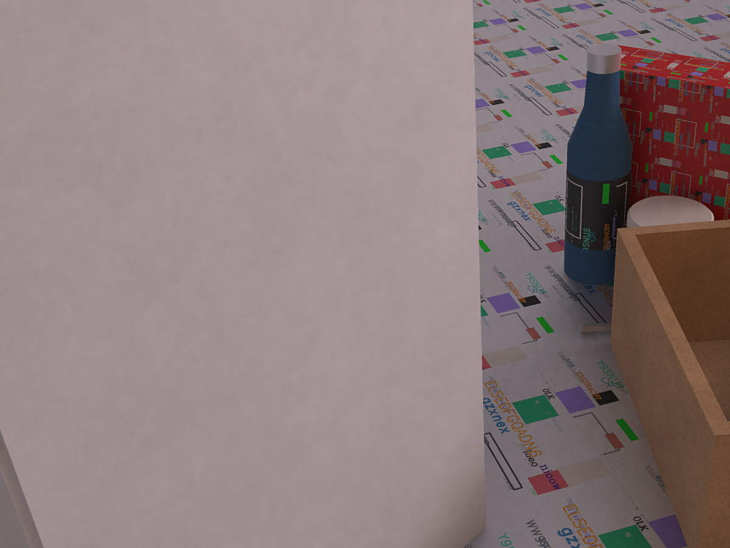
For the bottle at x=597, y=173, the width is 0.058 meters.
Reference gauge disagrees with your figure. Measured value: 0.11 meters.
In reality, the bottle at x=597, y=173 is 0.11 meters wide.
